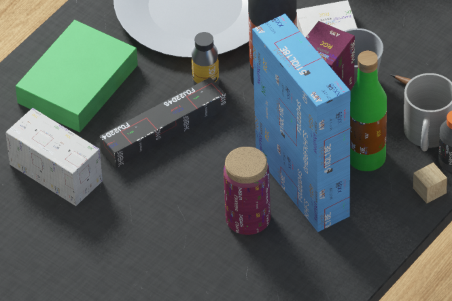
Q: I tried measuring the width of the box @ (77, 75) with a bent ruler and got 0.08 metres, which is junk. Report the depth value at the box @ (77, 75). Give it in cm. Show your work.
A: Actual size ≈ 17.2 cm
Edges: (43, 114), (110, 36)
Apparent size = √((110 − 43)² + (114 − 36)²) = 103 px
Focal length ≈ 3070 px
Depth = focal length × actual size / apparent size = 3070 × 17.2 / 103 = 512.7 cm
